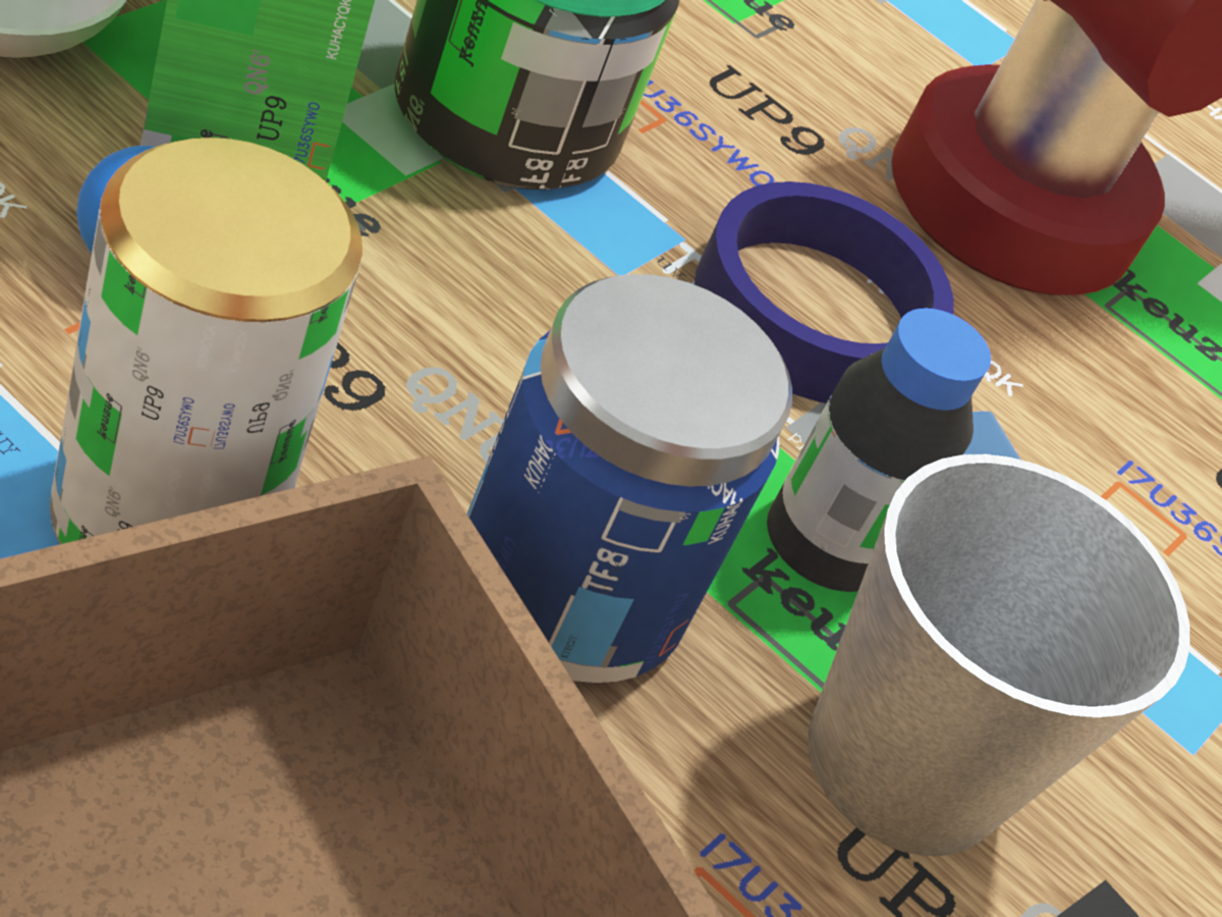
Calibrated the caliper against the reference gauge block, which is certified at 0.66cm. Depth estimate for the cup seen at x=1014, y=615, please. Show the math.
True span: about 11.6 cm
Endpoints: (811, 764), (1123, 517)
Span in pixels = sqrt((1123 - 811)^2 + (764 - 517)^2) = 398 px
Focal length: about 2060 px
Distance from the camera = focal length * true span / span in pixels = 2060 * 11.6 / 398 = 60.0 cm
